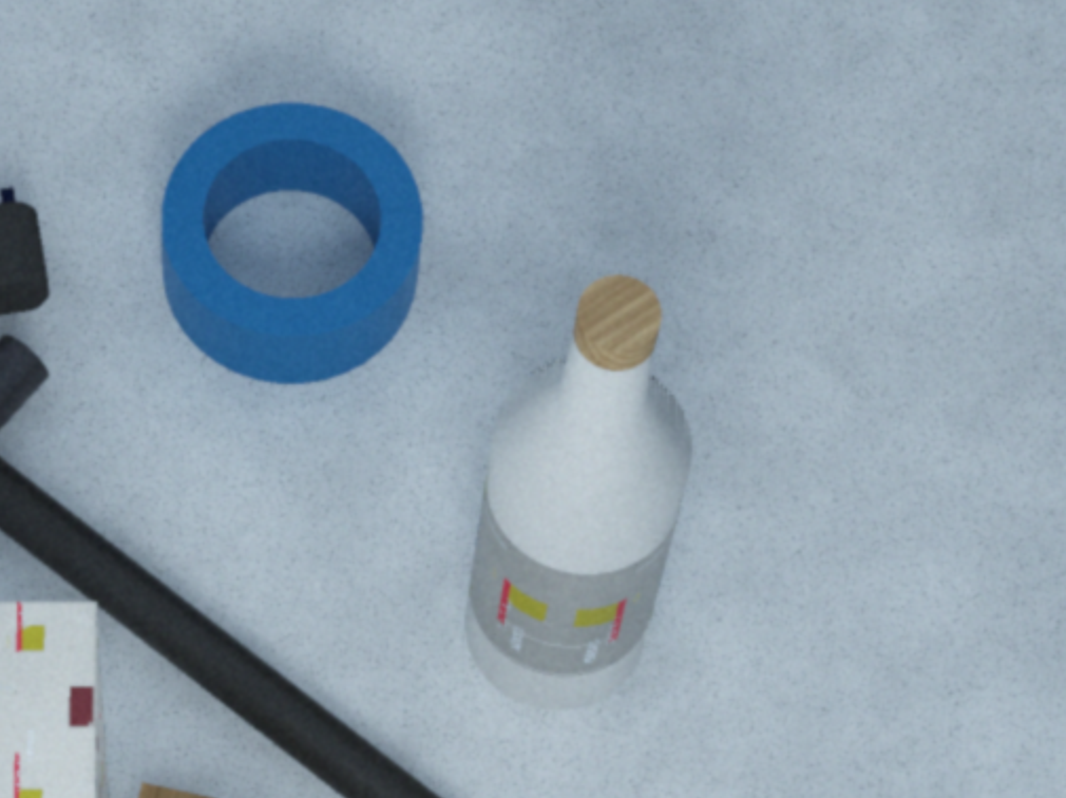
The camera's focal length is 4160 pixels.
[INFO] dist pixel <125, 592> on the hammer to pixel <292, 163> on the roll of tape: 0.7 feet.
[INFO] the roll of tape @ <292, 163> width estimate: 0.4 feet.
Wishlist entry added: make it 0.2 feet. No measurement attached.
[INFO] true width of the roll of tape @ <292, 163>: 0.4 feet.
